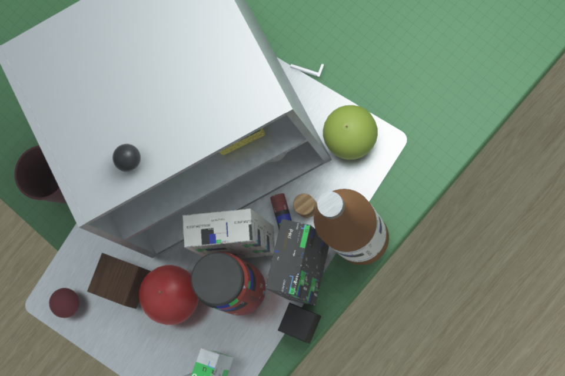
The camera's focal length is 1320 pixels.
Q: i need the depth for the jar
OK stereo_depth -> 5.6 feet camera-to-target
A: 5.6 feet
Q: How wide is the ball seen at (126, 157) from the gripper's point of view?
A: about 0.1 feet
